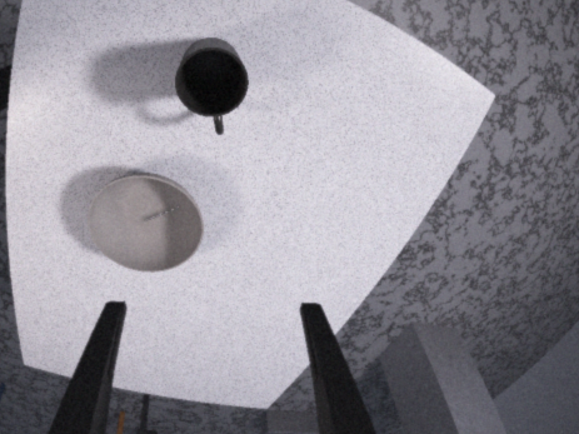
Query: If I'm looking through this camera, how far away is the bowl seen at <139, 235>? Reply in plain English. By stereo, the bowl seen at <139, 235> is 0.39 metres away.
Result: I'll go with the given 0.39 metres.
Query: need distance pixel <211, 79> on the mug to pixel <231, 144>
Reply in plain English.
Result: It comes to 0.071 metres.
